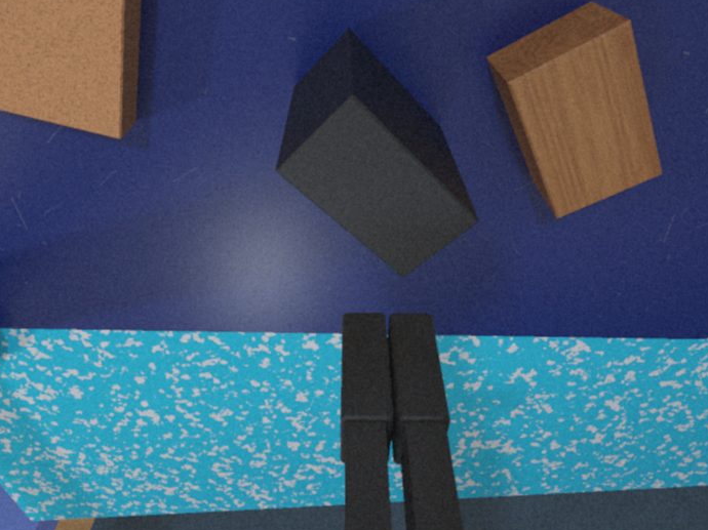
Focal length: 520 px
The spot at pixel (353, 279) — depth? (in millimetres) 328 mm
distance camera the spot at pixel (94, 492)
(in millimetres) 471 mm
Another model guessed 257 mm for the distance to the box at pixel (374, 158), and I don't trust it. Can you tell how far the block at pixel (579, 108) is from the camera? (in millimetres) 223 mm
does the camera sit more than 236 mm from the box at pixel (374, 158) No
